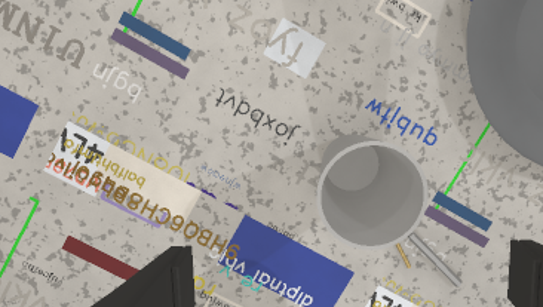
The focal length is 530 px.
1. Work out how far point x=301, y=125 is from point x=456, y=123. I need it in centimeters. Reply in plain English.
Straight-line distance, point x=301, y=125 to point x=456, y=123: 13.6 cm.
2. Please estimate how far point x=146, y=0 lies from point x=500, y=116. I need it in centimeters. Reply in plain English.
In the real scene, point x=146, y=0 and point x=500, y=116 are separated by 31 cm, point to point.
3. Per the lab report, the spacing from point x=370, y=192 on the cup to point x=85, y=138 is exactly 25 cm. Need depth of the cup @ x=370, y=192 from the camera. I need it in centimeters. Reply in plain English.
The camera is separated from the cup @ x=370, y=192 by 45 cm.
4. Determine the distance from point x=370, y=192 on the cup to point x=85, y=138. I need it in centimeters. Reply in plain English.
The segment joining point x=370, y=192 on the cup and point x=85, y=138 has a length of 25 cm.
